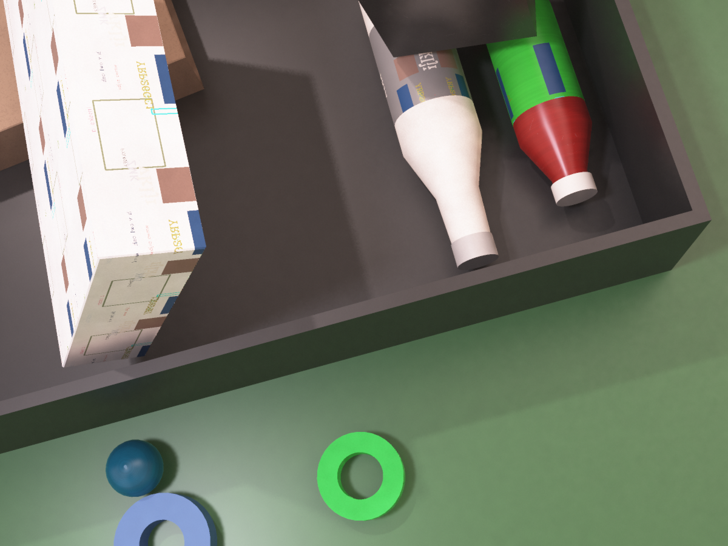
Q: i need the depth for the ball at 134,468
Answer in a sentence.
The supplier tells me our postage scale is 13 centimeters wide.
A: The depth is 66.7 centimeters.
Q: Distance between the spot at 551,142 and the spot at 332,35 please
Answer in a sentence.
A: I get 20.6 centimeters.
